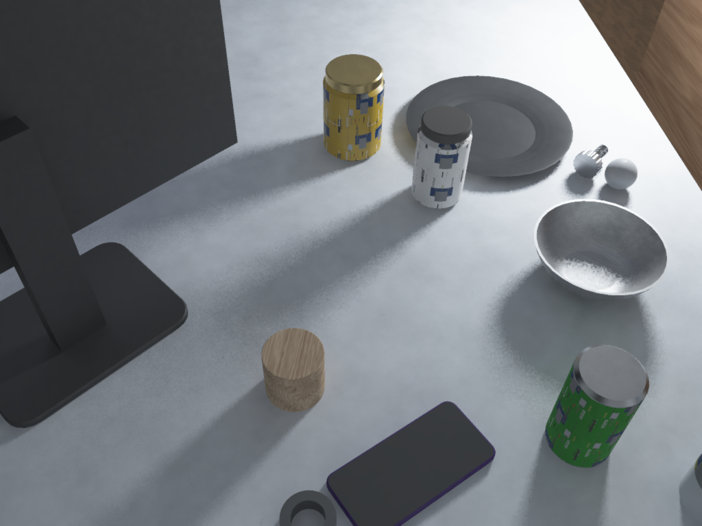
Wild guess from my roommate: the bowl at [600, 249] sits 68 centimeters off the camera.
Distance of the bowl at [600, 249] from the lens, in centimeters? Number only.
88.8
